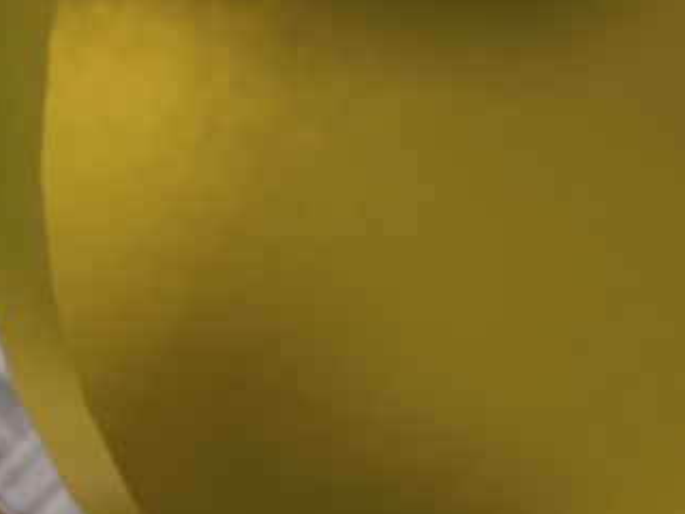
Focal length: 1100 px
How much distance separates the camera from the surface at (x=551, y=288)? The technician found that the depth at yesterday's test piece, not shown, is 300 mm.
45 mm

